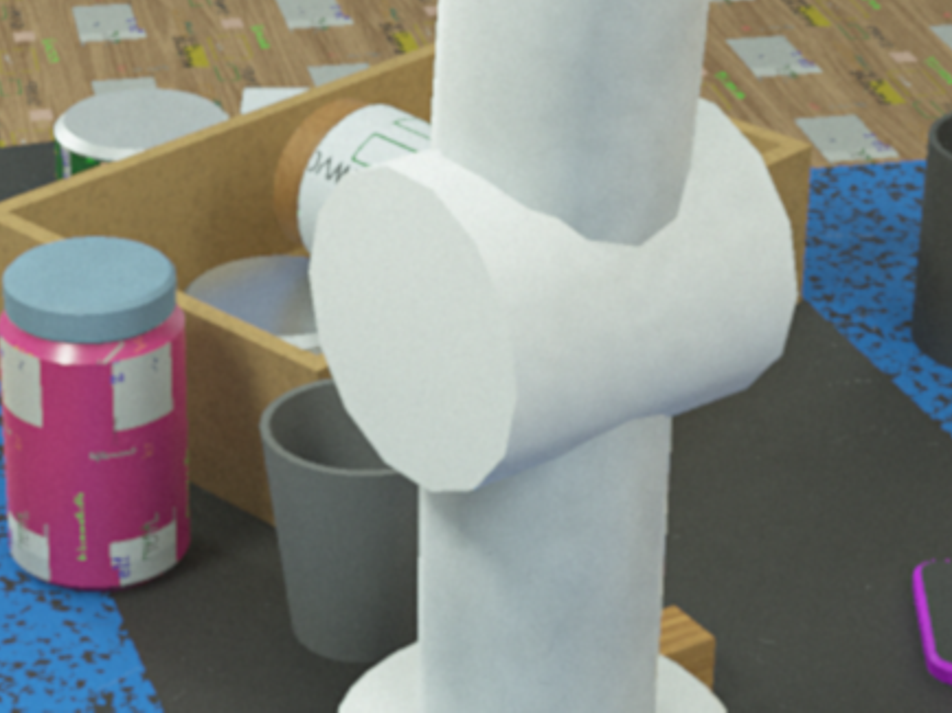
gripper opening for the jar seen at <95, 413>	6.5 centimeters
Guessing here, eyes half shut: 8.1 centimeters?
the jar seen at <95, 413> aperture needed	6.5 centimeters
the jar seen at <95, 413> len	12.8 centimeters
